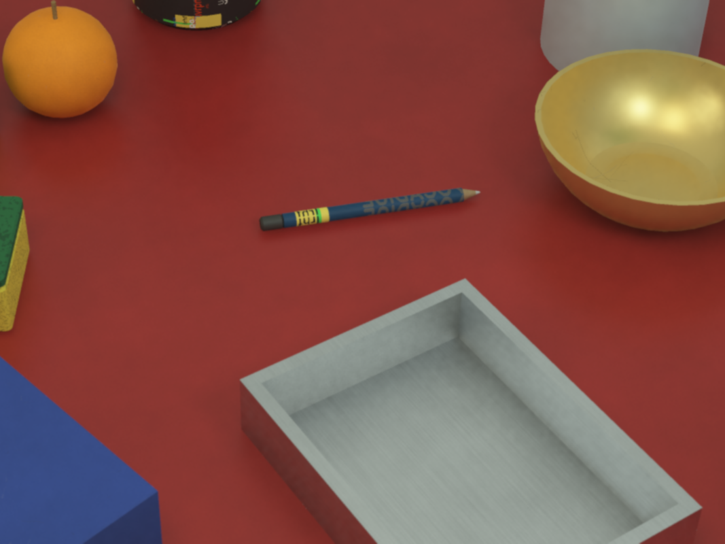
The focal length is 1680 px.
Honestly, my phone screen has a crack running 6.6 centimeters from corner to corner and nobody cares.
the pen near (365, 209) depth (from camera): 84.9 centimeters
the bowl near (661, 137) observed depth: 89.9 centimeters
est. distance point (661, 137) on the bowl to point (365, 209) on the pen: 17.1 centimeters
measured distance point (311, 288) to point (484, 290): 8.4 centimeters
